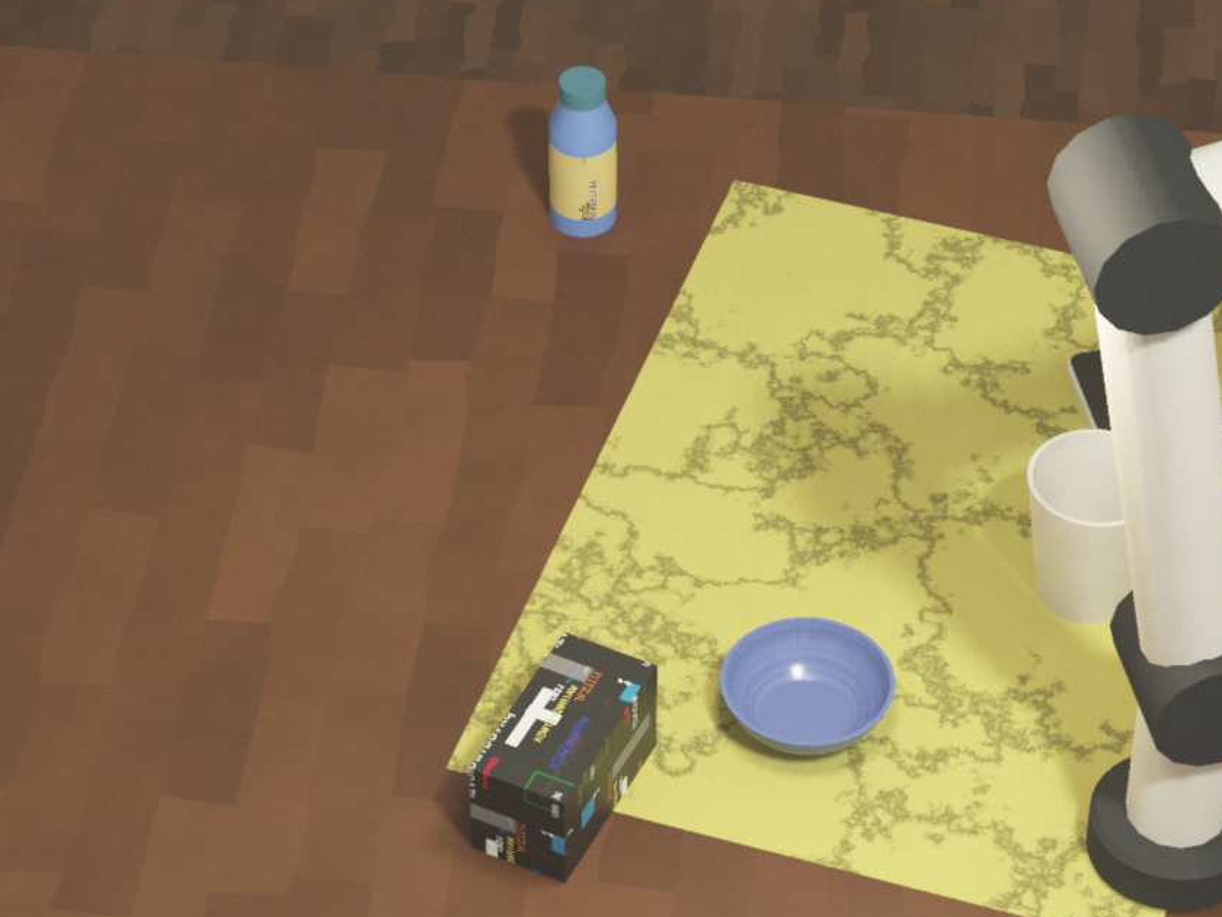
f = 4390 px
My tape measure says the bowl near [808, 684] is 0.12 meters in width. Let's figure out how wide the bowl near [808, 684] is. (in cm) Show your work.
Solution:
Real span ≈ 12.0 cm, as given
So the width is 12.0 cm.
